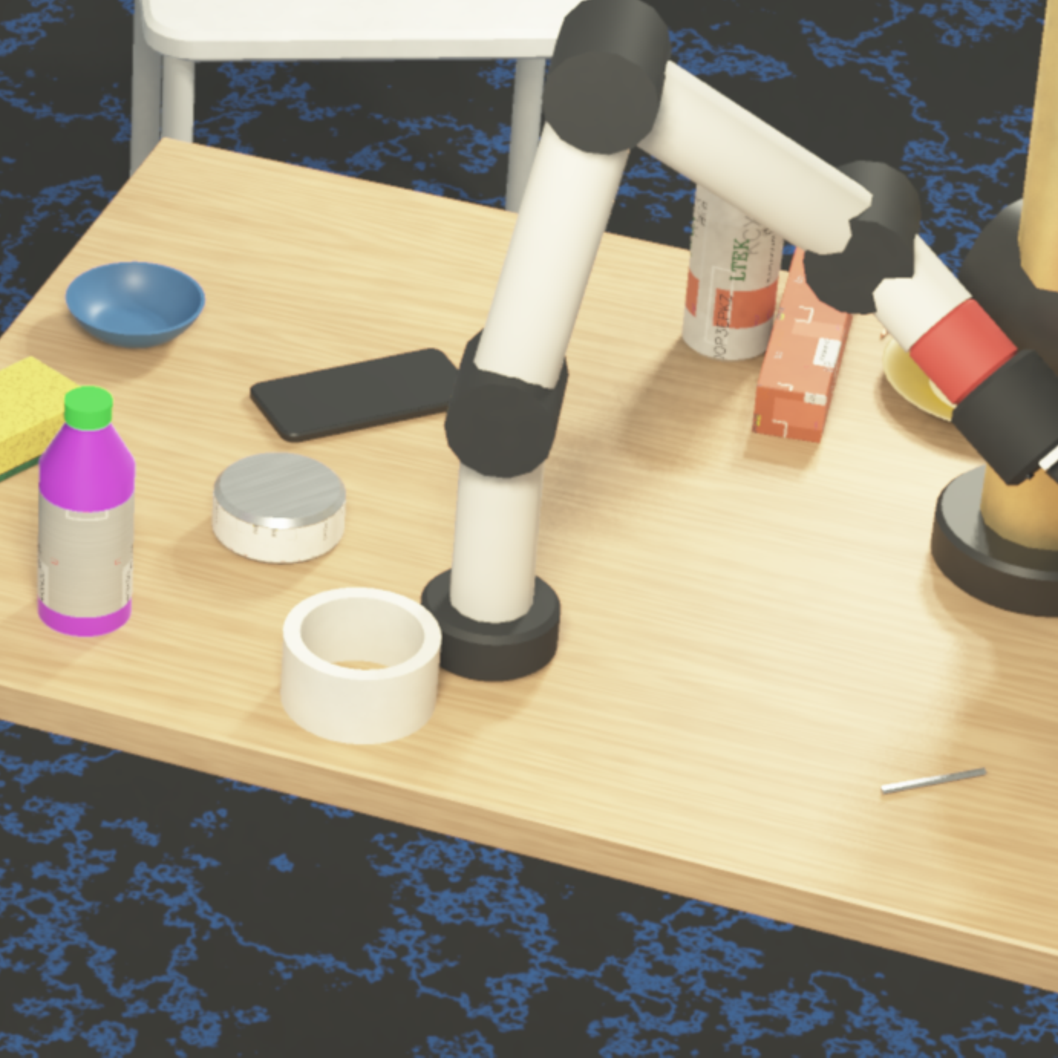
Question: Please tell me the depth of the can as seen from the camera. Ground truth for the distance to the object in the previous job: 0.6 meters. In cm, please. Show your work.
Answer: Physical span ≈ 8.3 cm
Opposite edges: (214, 505), (344, 511)
Span in the image = √((344 − 214)² + (511 − 505)²) = 130 px
Focal length ≈ 4540 px
Distance = focal length × physical span / span in the image = 4540 × 8.3 / 130 = 289.9 cm
